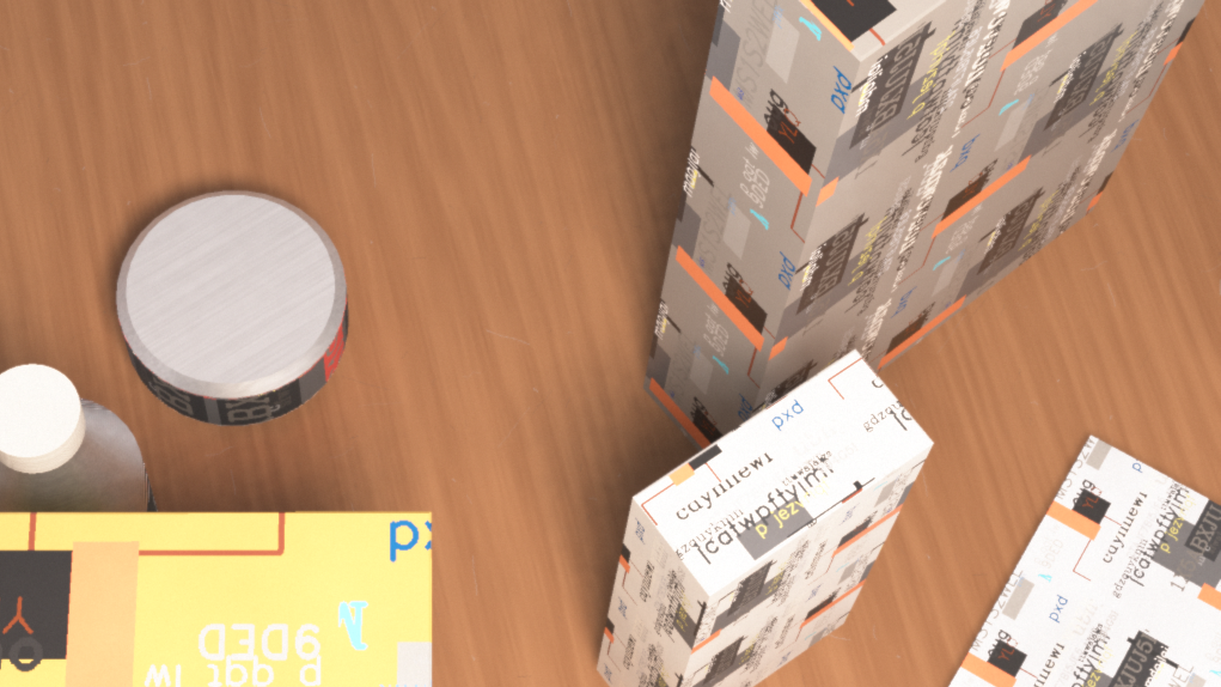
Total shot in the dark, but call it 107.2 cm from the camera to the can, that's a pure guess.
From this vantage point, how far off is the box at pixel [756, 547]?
~71.9 cm.
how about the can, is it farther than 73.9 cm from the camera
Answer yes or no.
Yes.
